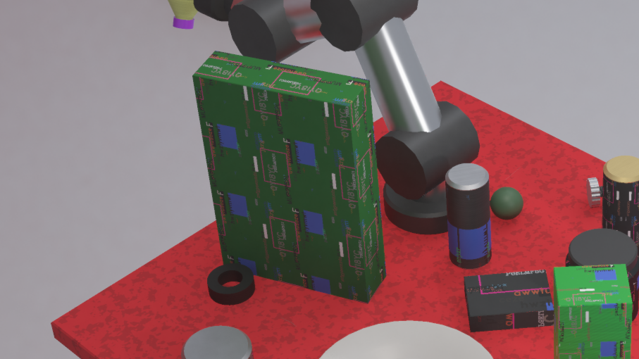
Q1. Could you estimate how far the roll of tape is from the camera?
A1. 2.06 metres

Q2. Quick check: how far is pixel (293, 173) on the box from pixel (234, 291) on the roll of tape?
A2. 0.19 metres

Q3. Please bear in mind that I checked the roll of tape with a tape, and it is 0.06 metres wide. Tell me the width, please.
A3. 0.06 metres

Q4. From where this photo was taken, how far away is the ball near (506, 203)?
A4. 2.18 metres

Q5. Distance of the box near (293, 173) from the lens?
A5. 2.02 metres

